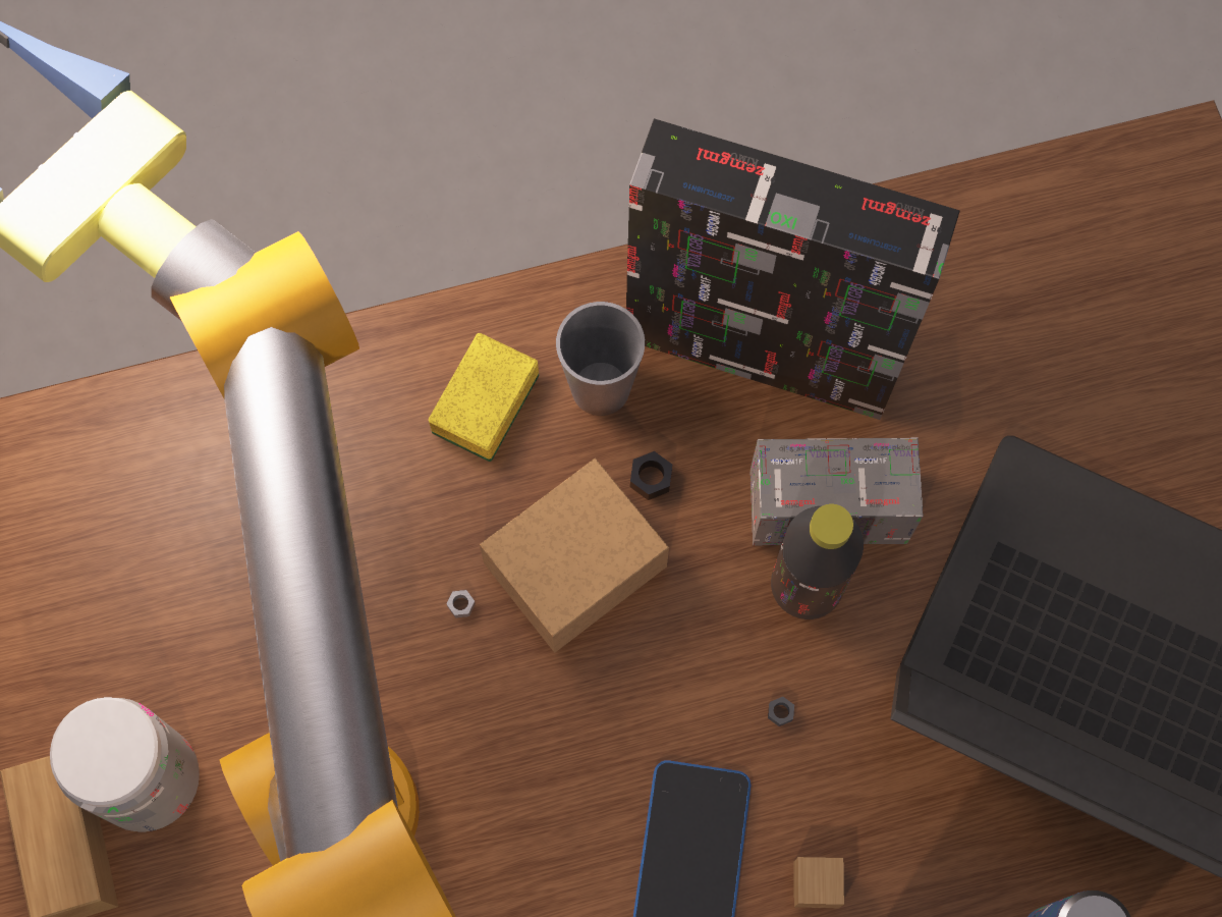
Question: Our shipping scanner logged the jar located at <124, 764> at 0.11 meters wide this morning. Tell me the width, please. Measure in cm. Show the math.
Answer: Real size = 11.0 cm, as given
So the width is 11.0 cm.
